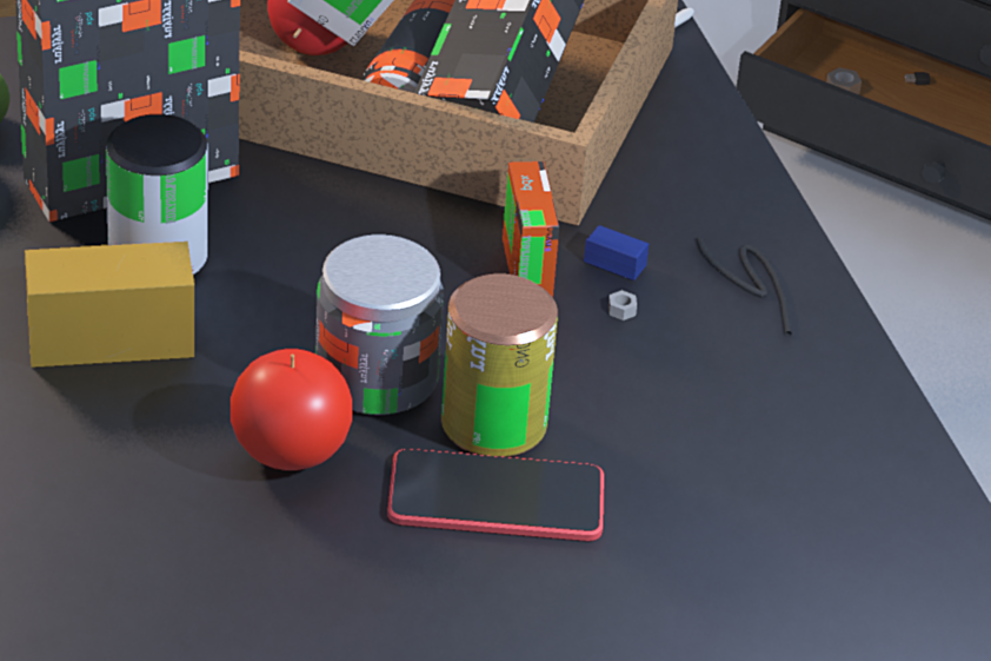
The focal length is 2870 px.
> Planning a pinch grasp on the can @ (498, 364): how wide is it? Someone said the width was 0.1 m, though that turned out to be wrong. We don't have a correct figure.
roughly 0.07 m
